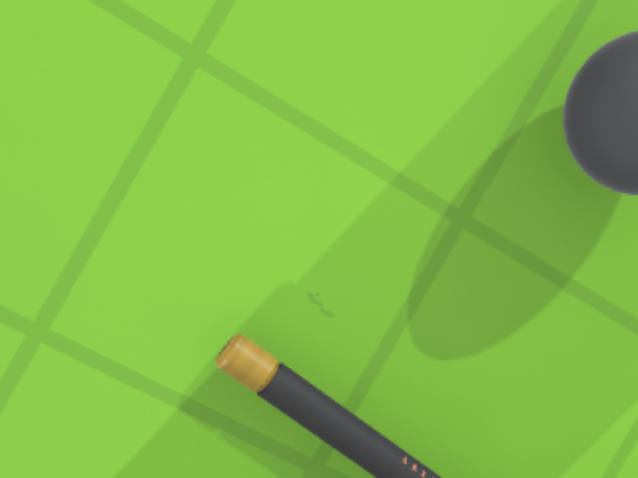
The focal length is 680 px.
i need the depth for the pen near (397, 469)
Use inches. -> 5.1
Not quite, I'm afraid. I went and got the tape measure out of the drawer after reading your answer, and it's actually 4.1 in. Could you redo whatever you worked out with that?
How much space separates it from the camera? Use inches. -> 4.1
